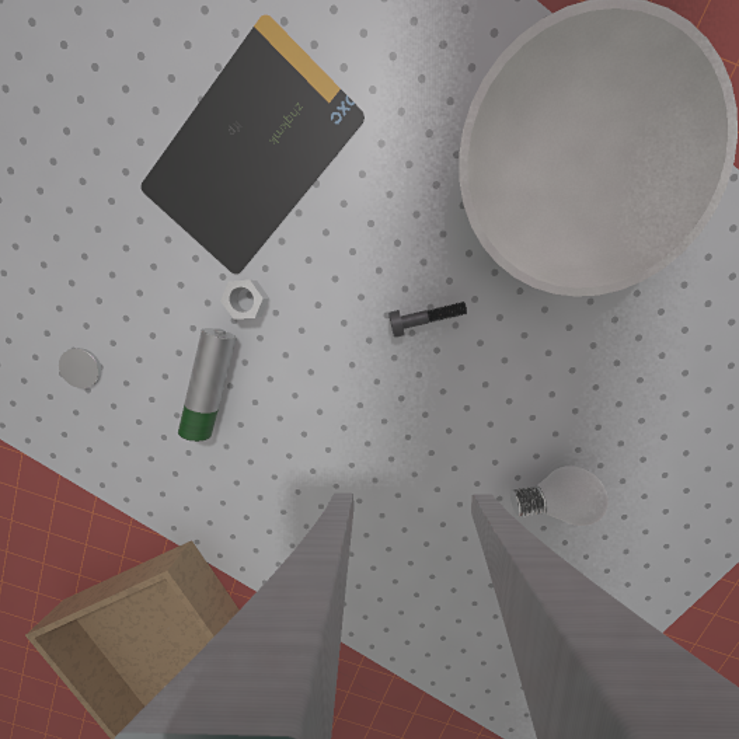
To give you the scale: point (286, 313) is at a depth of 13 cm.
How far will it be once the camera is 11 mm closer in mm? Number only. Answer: 119
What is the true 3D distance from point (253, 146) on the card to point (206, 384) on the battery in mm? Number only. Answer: 87
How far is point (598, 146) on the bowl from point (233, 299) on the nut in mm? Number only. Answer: 138
